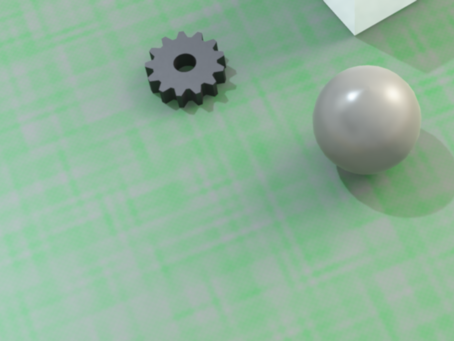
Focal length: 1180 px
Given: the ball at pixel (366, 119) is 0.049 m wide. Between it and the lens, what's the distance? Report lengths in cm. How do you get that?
Real size: about 4.9 cm, as given
Endpoints: (328, 81), (405, 158)
Apparent size = sqrt((405 - 328)^2 + (158 - 81)^2) = 109 px
Distance from the camera = focal length * real size / apparent size = 1180 * 4.9 / 109 = 53.0 cm
